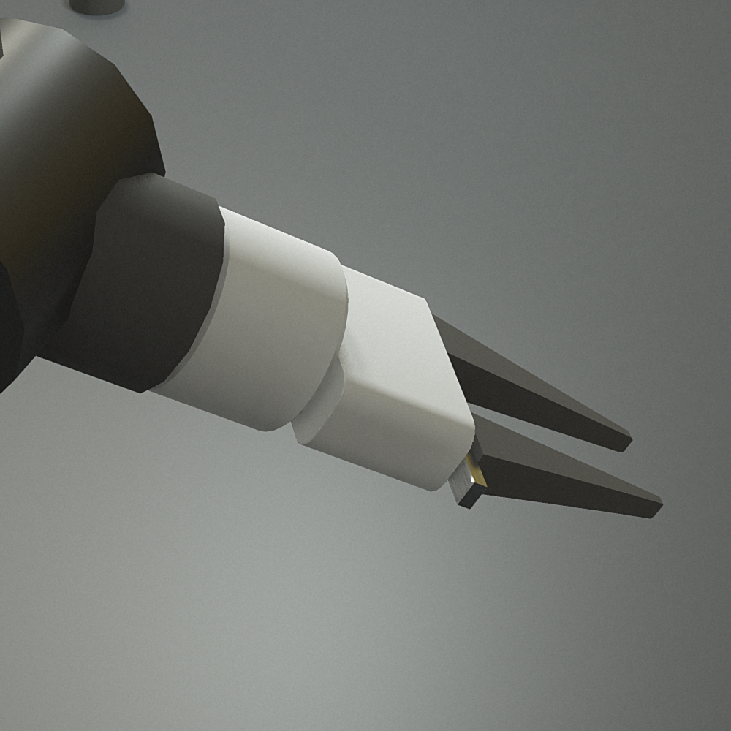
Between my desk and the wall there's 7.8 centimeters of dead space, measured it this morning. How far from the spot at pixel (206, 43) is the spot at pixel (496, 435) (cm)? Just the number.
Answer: 55.4
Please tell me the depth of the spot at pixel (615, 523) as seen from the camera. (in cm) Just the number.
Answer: 97.7
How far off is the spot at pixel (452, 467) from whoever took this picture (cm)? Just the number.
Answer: 77.2
